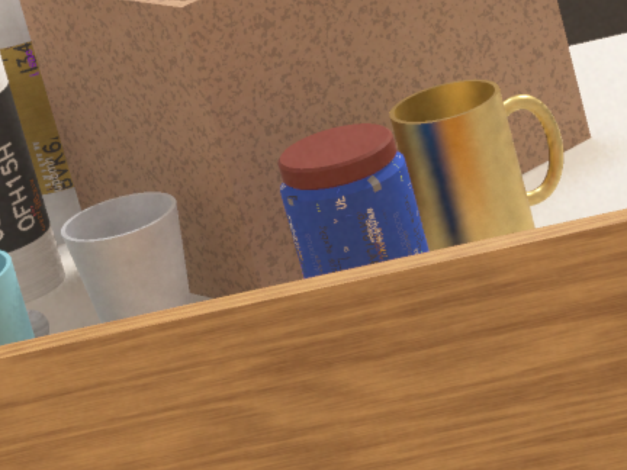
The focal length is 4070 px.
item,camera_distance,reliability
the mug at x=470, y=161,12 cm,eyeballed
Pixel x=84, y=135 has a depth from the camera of 282 cm.
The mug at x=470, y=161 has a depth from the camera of 266 cm.
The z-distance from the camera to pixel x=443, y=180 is 267 cm.
